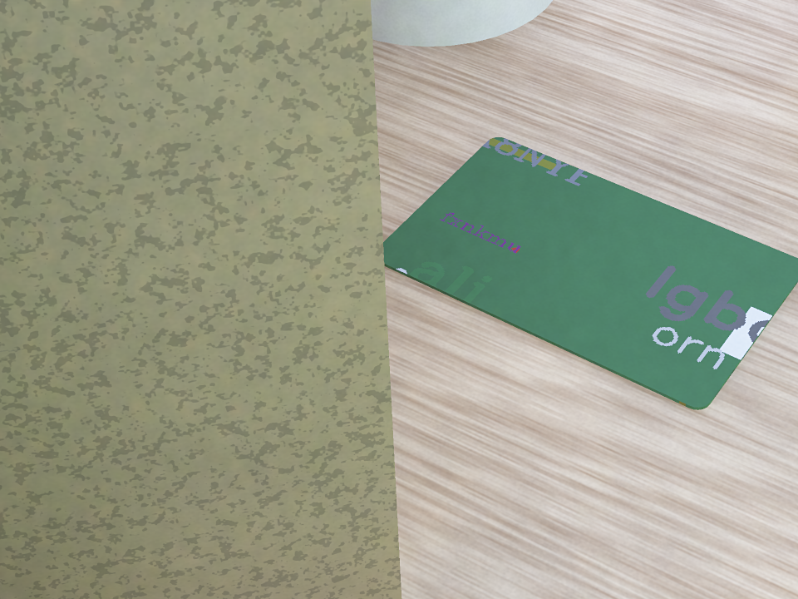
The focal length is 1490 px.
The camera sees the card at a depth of 341 millimetres.
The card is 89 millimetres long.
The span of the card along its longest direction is 89 millimetres.
